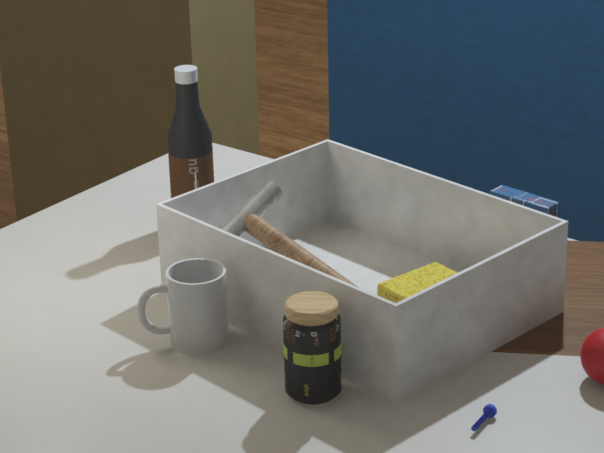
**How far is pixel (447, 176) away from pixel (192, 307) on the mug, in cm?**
94 cm

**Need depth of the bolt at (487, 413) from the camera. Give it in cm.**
163 cm

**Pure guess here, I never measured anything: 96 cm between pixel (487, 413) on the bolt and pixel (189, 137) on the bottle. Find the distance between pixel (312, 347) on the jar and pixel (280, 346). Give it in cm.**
16 cm

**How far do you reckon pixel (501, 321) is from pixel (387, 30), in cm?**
92 cm

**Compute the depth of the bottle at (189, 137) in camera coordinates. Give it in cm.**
202 cm

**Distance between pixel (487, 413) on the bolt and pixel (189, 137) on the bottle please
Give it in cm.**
61 cm

